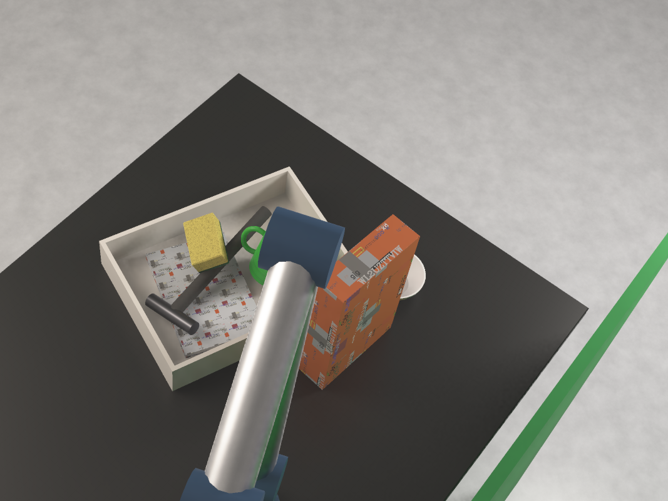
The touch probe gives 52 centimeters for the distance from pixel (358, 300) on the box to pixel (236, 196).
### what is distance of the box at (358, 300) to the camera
208 centimeters.

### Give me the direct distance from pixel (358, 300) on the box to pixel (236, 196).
I get 52 centimeters.

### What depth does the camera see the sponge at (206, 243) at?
234 centimeters from the camera.

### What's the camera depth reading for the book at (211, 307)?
The camera is 237 centimeters from the book at (211, 307).

